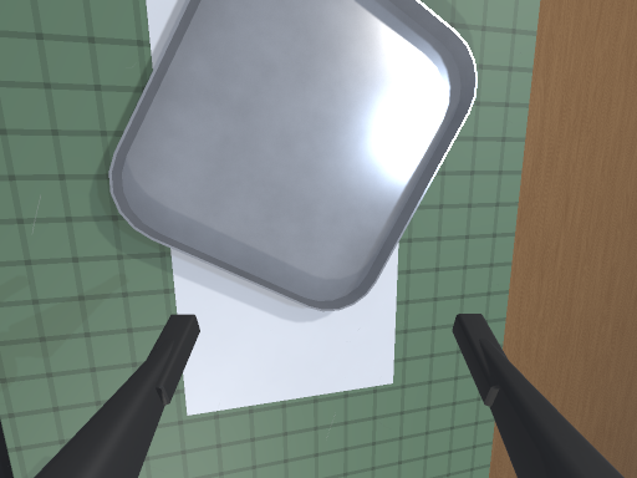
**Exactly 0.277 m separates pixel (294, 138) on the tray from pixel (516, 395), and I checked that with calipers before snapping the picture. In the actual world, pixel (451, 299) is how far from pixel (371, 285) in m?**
~0.119 m

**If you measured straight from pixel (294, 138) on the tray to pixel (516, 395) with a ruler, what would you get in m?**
0.277 m

